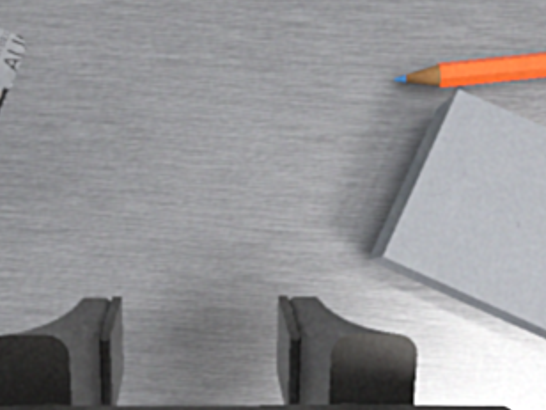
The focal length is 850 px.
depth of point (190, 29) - 0.256 m
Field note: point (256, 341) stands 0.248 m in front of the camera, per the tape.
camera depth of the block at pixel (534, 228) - 0.23 m
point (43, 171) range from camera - 0.25 m
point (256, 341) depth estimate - 0.248 m
